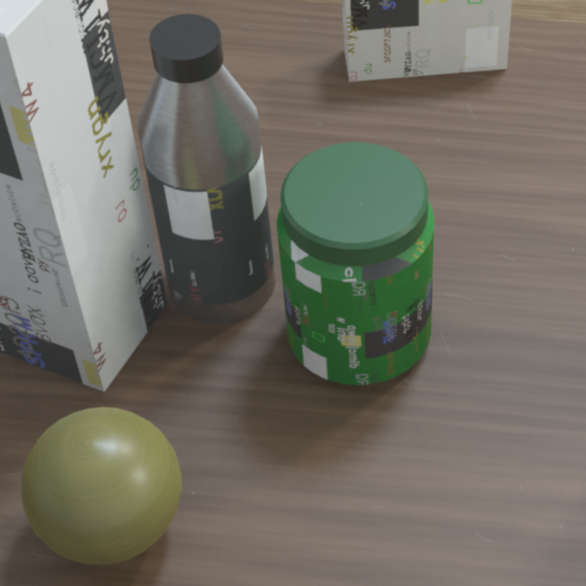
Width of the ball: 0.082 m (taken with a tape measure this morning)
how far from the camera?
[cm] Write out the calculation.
Actual span = 8.2 cm (your figure)
Endpoints: (21, 486), (181, 486)
Span in the image = 181 − 21 = 160 px
Focal length ≈ 1410 px
Distance = focal length × actual span / span in the image = 1410 × 8.2 / 160 = 72.3 cm
